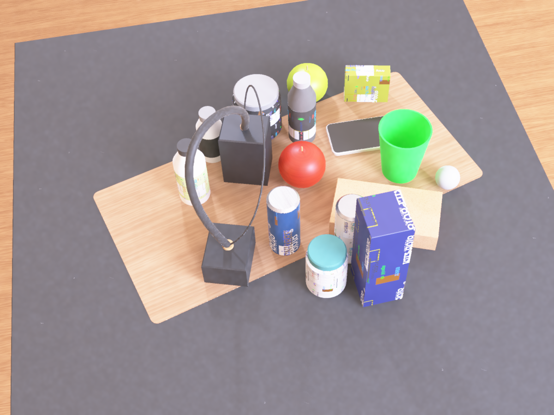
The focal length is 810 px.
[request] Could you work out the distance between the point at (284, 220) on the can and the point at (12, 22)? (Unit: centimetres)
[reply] 220 centimetres
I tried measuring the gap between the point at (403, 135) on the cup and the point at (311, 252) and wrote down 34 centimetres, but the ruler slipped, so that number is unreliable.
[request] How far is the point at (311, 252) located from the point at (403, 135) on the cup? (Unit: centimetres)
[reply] 32 centimetres
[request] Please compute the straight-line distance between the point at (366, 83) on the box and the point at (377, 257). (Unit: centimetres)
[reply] 46 centimetres
